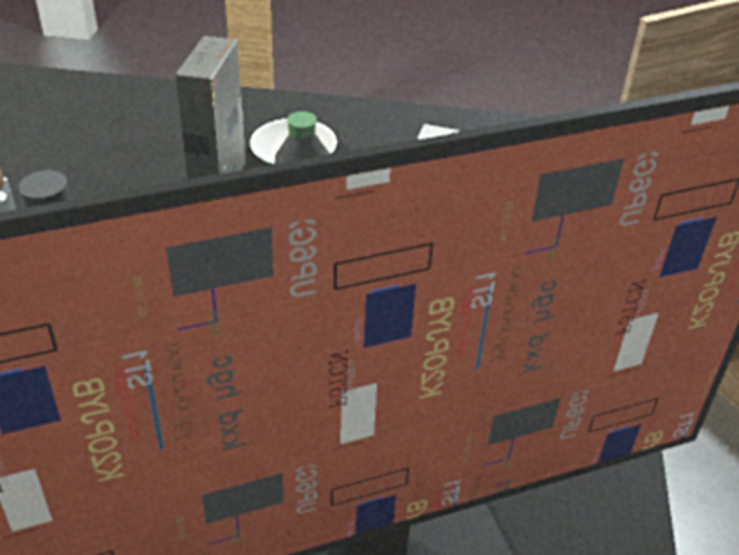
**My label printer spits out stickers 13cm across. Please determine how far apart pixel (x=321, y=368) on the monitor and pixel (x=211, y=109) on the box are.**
51.2cm or so.

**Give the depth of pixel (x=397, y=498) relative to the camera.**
Around 61.6cm.

